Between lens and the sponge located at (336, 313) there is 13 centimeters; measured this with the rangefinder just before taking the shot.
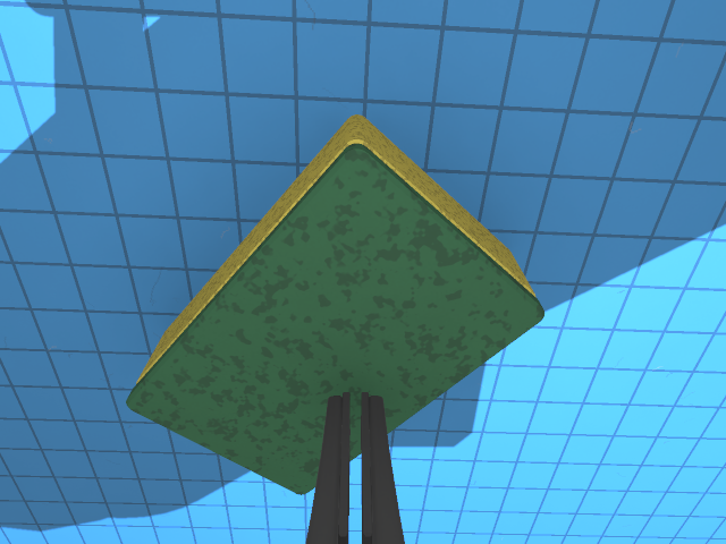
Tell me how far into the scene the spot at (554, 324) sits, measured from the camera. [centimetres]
17.9 centimetres
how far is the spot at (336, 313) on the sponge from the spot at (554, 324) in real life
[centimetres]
9.4 centimetres
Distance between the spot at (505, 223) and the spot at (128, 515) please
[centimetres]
23.3 centimetres
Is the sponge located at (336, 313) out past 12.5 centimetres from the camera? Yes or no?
Yes
